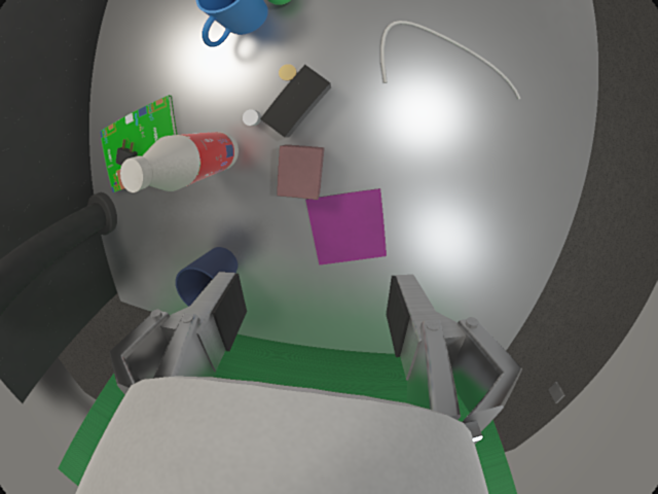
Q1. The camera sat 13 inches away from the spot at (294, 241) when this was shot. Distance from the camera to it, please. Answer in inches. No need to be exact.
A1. 13 inches.

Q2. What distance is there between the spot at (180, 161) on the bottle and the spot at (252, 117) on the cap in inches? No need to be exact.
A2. 5 inches.

